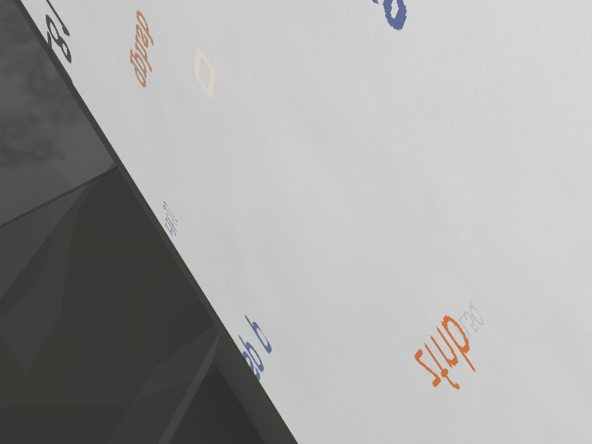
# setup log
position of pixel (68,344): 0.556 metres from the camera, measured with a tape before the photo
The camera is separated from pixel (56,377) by 0.55 metres.
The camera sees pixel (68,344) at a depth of 0.556 metres.
